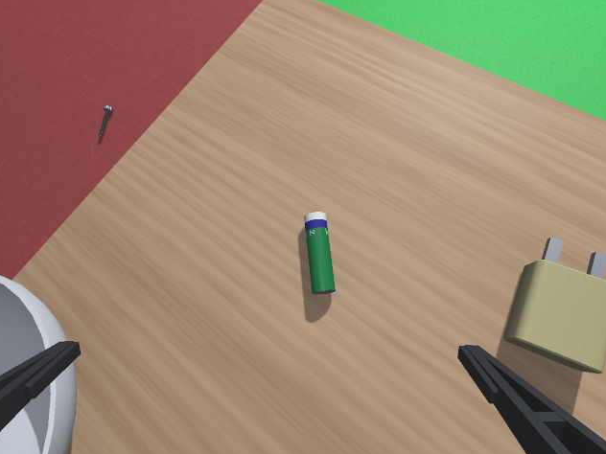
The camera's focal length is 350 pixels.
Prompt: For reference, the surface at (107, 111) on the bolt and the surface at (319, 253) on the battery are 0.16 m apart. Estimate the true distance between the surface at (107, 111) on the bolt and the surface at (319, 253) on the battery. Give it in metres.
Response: 0.16 m, as you mentioned.

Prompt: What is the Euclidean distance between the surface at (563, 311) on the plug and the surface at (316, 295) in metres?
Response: I get 0.093 m.

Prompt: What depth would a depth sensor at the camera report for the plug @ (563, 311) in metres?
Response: The depth is 0.125 m.

